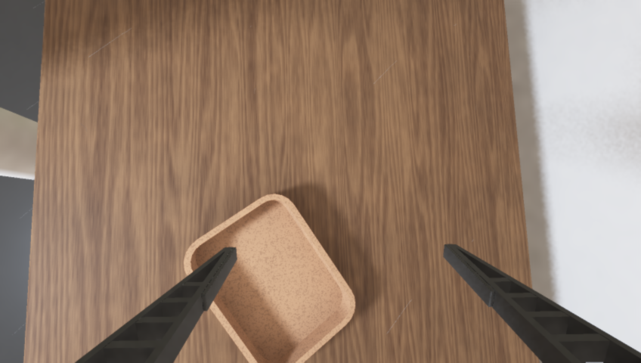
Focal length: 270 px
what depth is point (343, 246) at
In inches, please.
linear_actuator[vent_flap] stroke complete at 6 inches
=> 12 inches
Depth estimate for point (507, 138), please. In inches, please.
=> 16 inches
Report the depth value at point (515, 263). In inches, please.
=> 15 inches
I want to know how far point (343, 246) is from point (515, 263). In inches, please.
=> 10 inches
